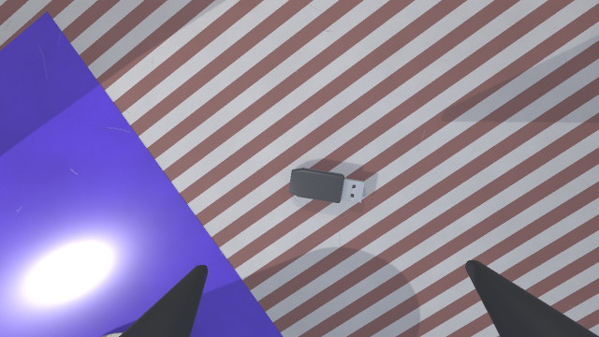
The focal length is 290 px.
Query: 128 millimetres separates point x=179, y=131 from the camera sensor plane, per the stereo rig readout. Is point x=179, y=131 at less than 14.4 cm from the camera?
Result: yes
